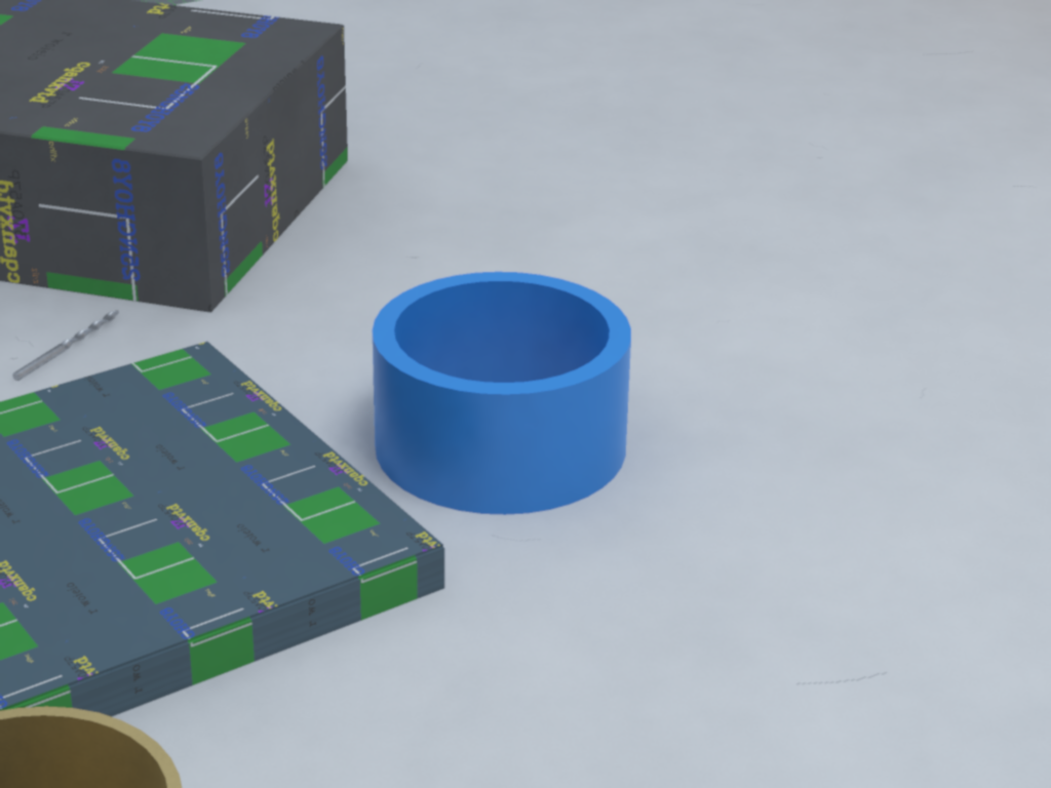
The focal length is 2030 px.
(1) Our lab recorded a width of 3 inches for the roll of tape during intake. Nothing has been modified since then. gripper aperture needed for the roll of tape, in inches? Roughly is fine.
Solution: 3
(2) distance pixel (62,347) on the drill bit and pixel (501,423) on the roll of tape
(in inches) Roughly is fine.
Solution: 7
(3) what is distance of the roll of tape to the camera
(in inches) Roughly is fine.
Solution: 23
